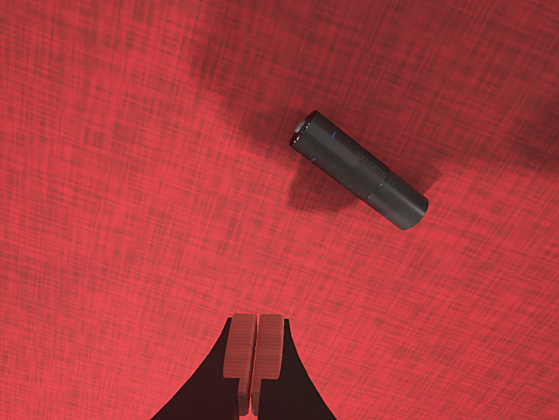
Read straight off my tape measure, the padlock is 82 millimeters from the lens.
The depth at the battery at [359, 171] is 127 millimeters.
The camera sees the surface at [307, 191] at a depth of 147 millimeters.
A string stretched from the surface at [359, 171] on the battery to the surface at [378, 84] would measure 29 millimeters.
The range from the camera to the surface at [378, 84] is 129 millimeters.
